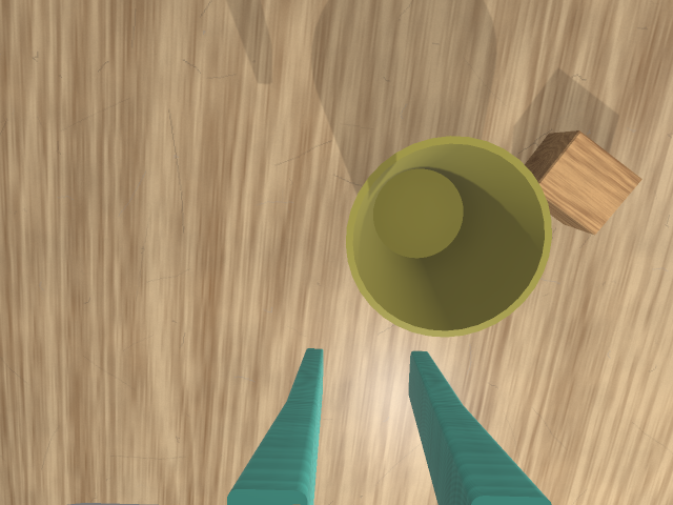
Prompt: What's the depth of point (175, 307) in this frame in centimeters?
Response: 29

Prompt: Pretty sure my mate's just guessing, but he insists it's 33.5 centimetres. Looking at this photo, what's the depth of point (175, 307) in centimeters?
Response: 29

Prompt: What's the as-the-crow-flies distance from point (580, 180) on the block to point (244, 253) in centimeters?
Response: 19.4

